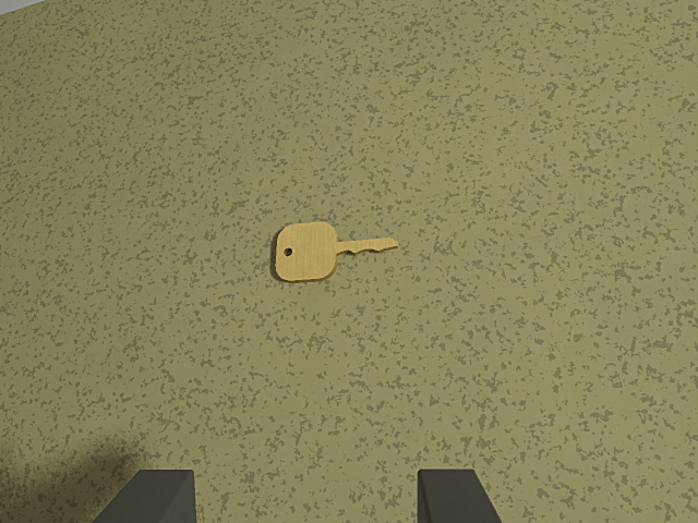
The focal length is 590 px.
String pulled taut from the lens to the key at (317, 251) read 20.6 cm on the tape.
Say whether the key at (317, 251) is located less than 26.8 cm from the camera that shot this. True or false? True.
